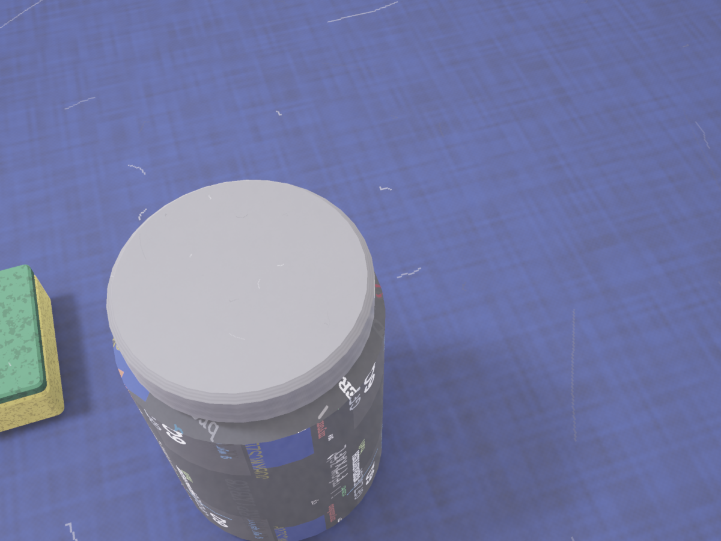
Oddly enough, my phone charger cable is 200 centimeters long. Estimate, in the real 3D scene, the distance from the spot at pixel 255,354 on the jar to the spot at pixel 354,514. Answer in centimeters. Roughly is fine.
That's roughly 12 centimeters.

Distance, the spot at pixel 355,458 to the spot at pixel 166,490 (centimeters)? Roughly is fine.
About 9 centimeters apart.

